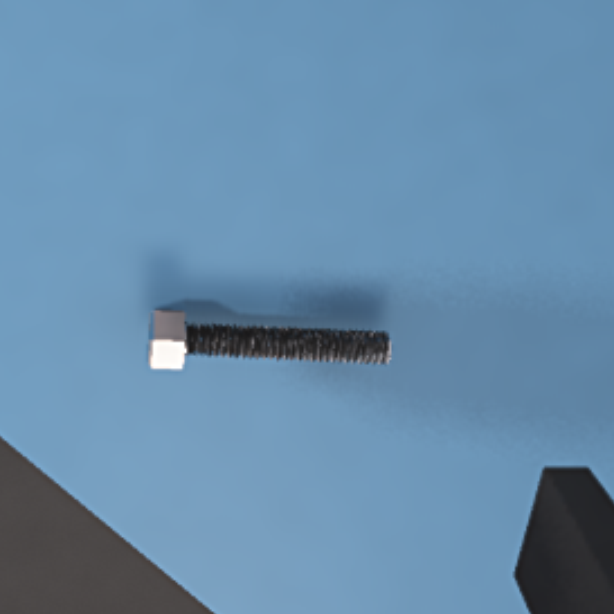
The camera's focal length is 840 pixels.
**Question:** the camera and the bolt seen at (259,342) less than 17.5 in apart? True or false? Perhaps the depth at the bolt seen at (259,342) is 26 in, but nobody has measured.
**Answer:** True.

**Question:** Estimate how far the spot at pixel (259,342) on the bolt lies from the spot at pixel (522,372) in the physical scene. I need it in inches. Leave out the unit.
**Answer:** 2.7

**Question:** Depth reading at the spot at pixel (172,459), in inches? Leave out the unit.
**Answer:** 8.5

